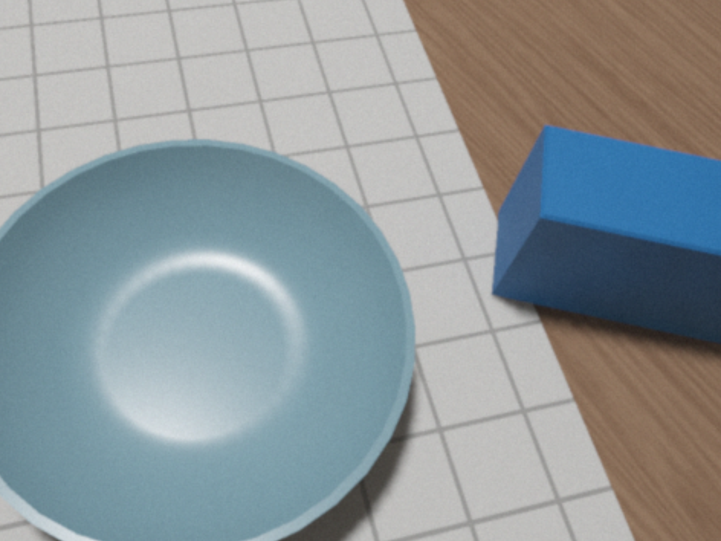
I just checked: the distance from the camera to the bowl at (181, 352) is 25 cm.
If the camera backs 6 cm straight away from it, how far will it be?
That would be 31 cm.
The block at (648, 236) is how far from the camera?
23.5 cm.
